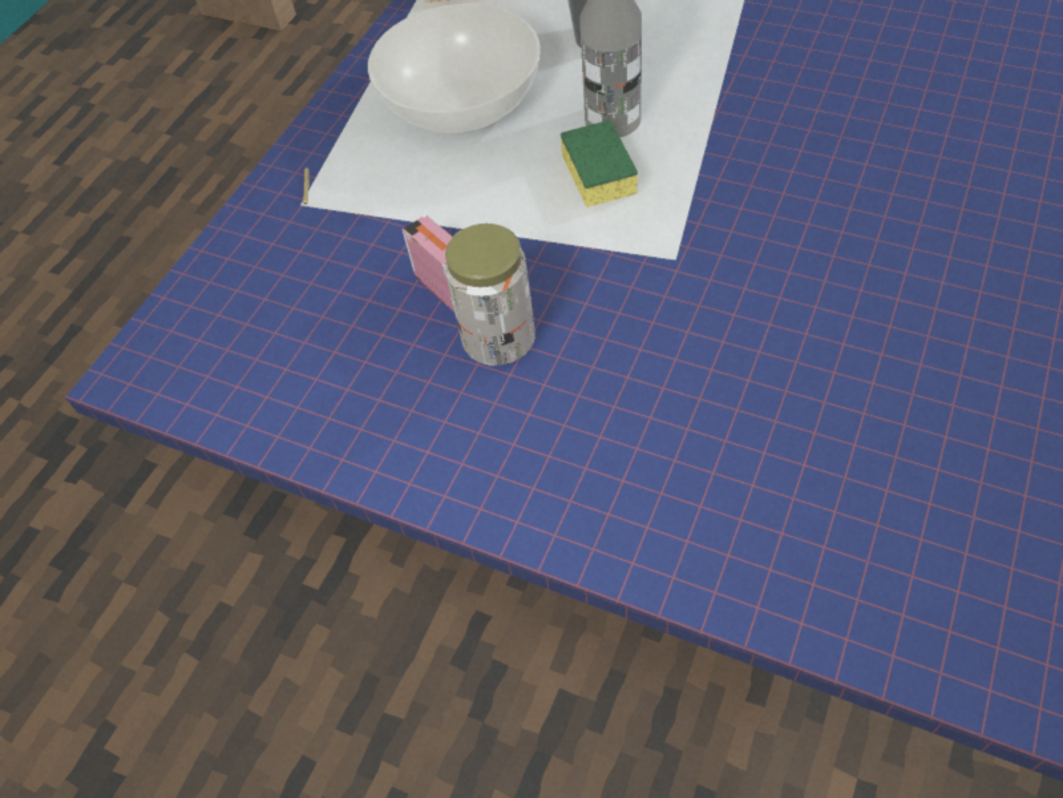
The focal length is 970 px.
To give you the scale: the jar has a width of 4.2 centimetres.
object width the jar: 4.2 centimetres
